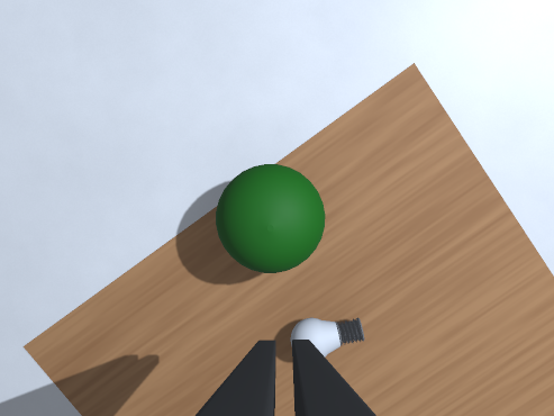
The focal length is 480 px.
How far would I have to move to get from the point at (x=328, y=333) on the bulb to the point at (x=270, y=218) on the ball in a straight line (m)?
That's roughly 0.086 m.

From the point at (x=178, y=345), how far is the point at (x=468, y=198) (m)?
Straight line: 0.193 m.

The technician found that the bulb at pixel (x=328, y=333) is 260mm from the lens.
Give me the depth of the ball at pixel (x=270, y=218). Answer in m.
0.215 m.

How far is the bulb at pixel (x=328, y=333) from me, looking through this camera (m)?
0.26 m from the camera.

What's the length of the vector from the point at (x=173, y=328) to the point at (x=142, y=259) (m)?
0.045 m

